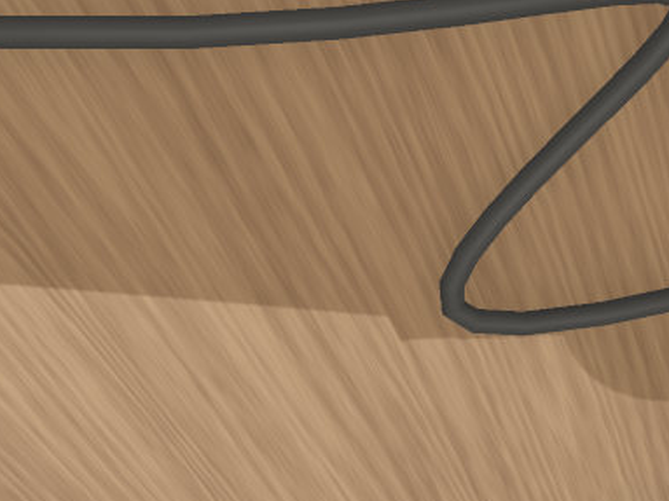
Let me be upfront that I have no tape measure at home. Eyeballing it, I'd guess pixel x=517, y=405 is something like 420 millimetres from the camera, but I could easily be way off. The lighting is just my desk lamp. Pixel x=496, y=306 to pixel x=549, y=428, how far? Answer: about 49 millimetres
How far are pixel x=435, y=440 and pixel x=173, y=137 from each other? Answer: about 118 millimetres
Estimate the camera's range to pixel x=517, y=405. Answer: about 215 millimetres
